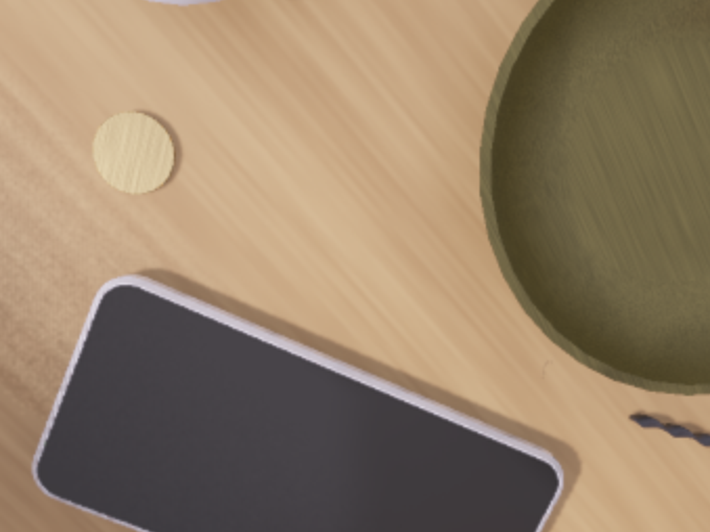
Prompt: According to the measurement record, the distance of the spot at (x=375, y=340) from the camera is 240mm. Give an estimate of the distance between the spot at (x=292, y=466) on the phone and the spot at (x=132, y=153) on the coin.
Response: Approx. 104mm

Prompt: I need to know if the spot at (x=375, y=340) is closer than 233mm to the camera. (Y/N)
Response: N

